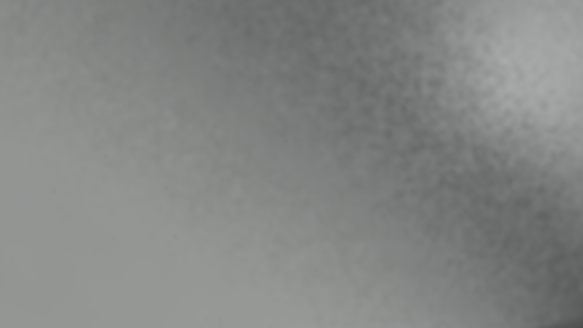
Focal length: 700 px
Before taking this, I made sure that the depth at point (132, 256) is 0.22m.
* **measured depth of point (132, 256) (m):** 0.22
